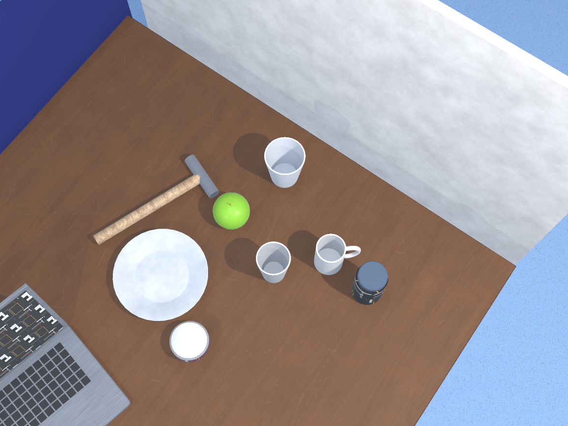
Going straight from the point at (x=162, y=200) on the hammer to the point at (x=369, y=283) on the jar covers 0.52 m.
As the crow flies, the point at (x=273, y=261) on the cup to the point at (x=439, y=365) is 0.43 m.
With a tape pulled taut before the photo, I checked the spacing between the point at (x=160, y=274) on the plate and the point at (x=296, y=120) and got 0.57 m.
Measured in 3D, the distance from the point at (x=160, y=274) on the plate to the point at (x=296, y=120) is 0.57 m.
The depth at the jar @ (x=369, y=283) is 1.63 m.
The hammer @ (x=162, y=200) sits 1.8 m from the camera.
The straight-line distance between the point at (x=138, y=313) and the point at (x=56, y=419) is 0.27 m.
